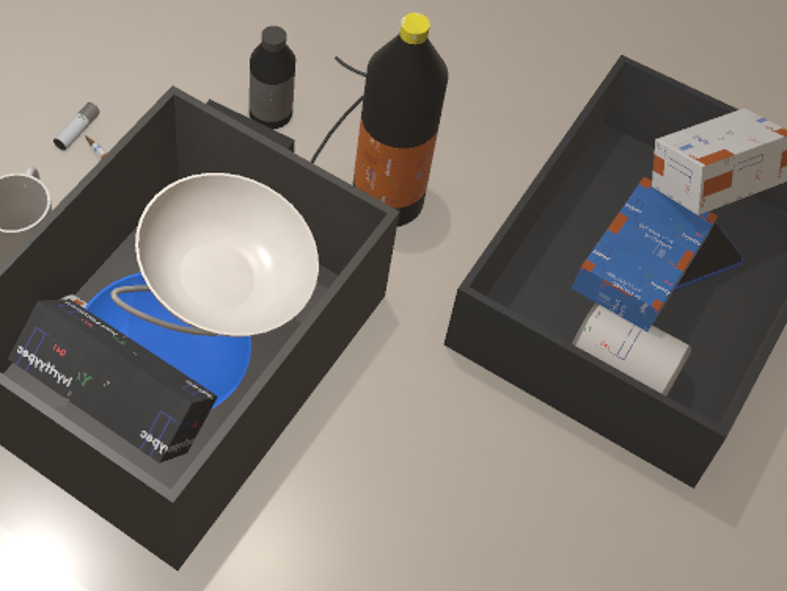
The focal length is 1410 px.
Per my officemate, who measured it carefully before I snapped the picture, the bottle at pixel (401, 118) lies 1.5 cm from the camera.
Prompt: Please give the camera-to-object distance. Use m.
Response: I think there's been a mix-up: it looks like 1.52 metres, not 1.5 cm.

